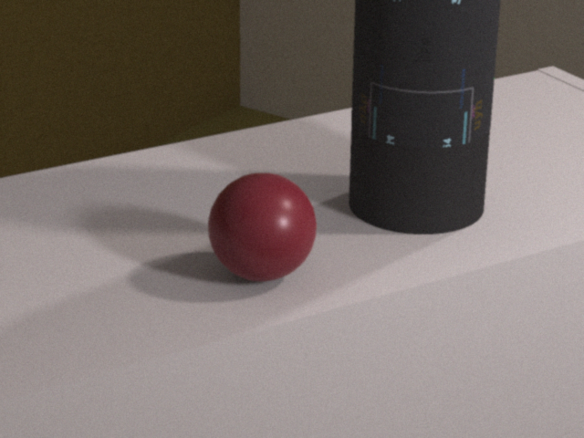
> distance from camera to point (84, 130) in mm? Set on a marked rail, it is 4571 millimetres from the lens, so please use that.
4571 millimetres
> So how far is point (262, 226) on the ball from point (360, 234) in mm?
91 millimetres
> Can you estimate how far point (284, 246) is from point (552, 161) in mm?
226 millimetres
